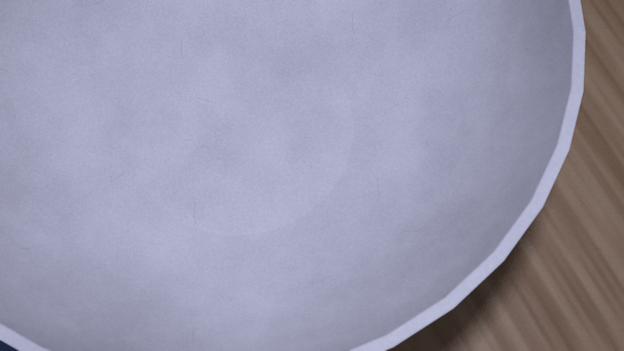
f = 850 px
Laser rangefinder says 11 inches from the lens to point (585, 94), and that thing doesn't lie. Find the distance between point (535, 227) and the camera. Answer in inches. 10.4
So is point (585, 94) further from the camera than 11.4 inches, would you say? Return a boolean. False
